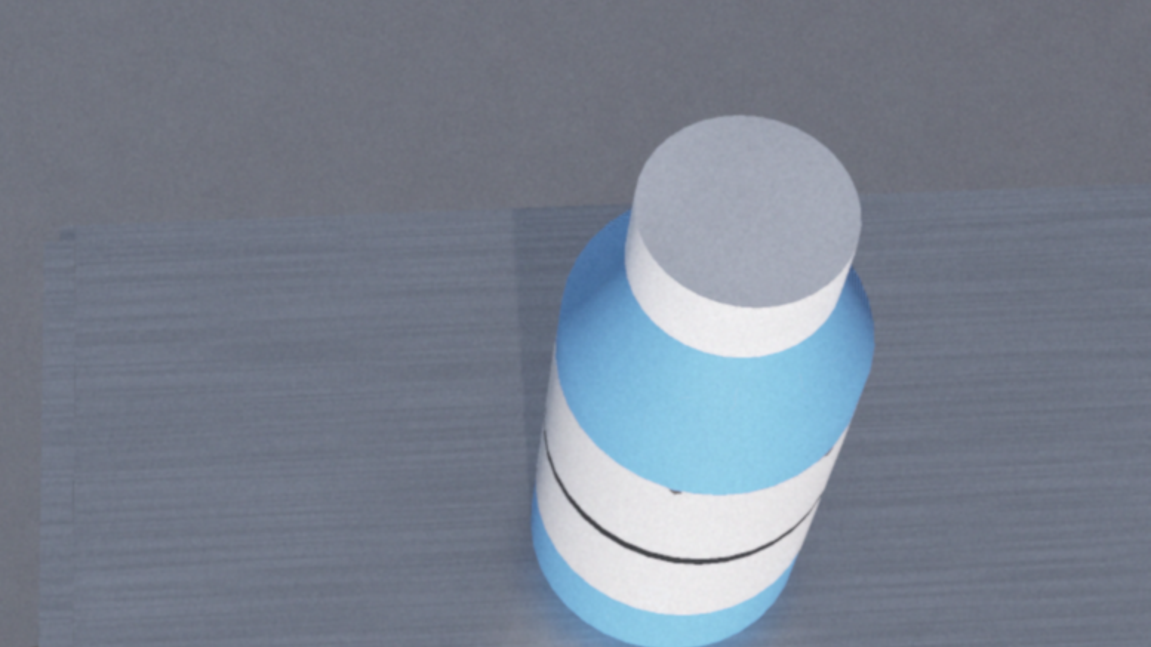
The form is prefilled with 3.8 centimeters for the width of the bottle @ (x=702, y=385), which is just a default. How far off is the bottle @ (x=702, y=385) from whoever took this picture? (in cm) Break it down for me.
True size ≈ 4.3 cm
Edge pixels: (558, 325), (843, 436)
Apparent size = √((843 - 558)² + (436 - 325)²) = 306 px
Focal length ≈ 2400 px
Depth = focal length × true size / apparent size = 2400 × 4.3 / 306 = 33.7 cm
